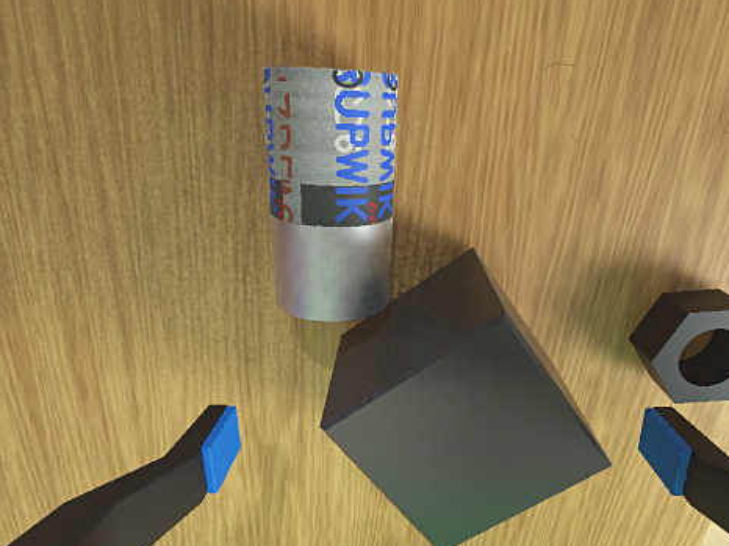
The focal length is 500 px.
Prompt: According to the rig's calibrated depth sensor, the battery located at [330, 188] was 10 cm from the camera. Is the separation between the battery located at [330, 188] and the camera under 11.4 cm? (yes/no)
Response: Yes

